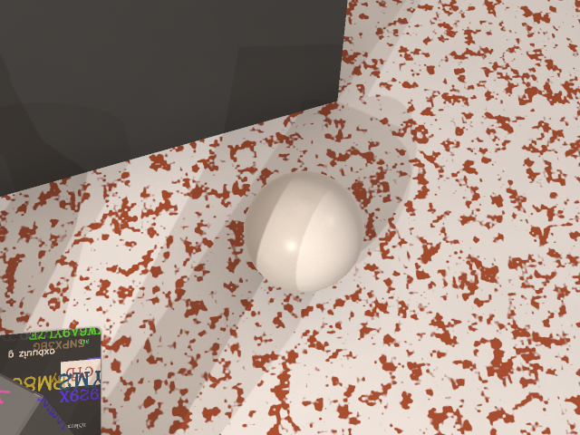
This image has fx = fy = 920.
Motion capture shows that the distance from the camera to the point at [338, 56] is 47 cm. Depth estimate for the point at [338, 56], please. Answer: 47 cm.
